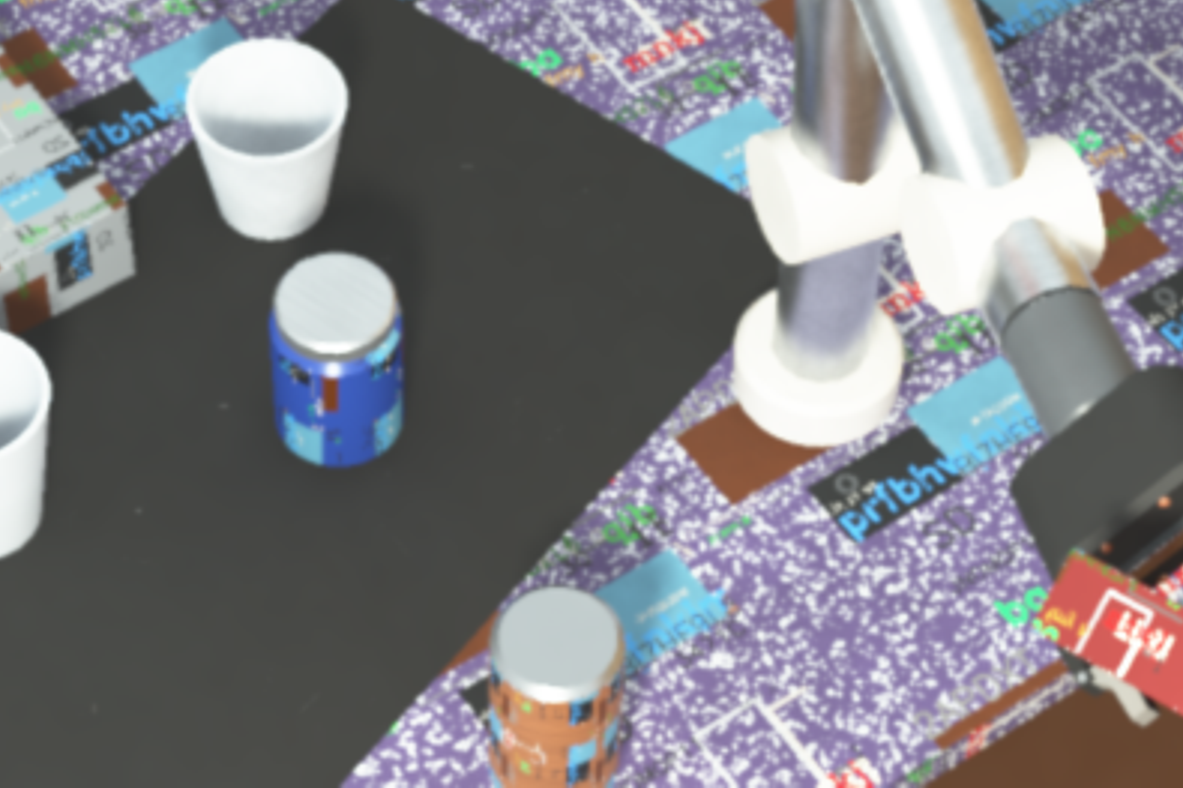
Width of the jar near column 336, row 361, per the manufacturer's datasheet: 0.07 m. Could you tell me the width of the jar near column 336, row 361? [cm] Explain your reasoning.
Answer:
Physical span = 7.0 cm, as given
There's nothing to calculate: the width is 7.0 cm.
